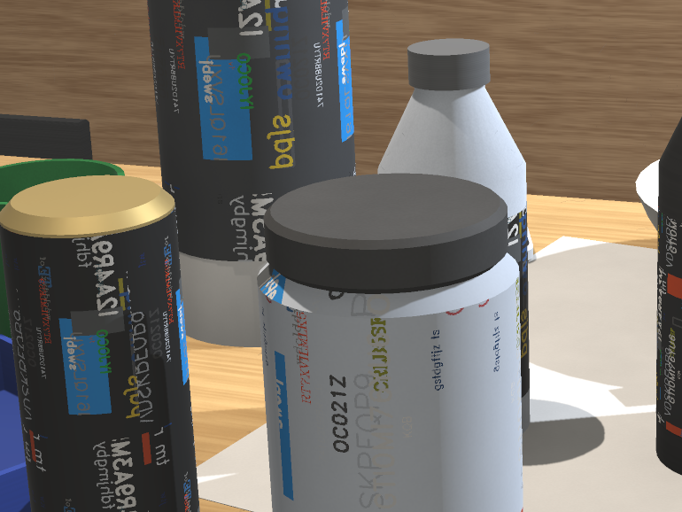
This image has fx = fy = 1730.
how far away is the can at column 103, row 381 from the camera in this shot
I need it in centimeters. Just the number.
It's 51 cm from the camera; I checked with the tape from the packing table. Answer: 51
